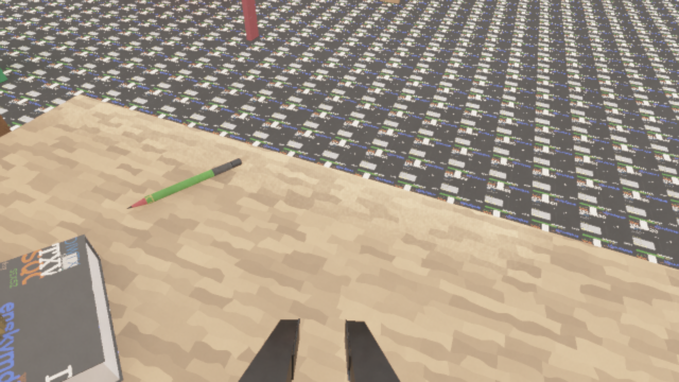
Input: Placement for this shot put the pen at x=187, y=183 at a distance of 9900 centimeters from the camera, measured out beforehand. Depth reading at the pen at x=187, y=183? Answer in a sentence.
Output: About 40 centimeters, going by the photo. Is 9900 centimeters a typo?
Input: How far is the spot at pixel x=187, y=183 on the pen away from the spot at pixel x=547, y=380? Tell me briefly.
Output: ~37 centimeters
